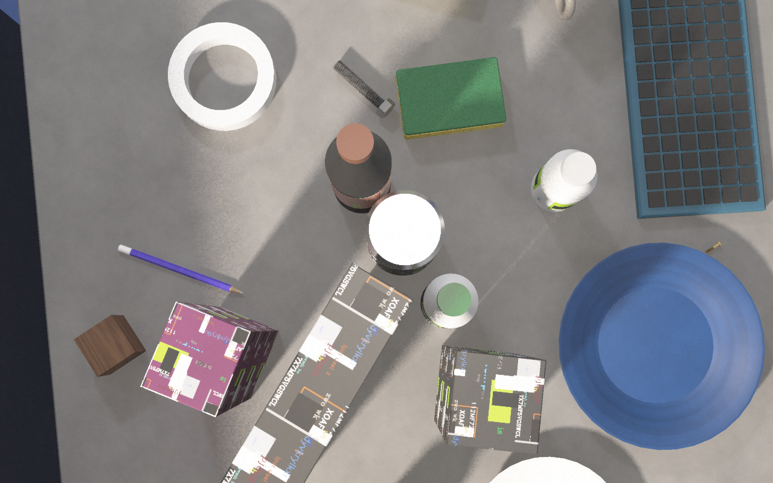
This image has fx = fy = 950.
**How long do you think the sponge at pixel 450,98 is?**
roughly 0.106 meters

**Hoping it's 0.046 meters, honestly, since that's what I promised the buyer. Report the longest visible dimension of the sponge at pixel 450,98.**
roughly 0.106 meters

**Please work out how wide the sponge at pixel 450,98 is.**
roughly 0.072 meters

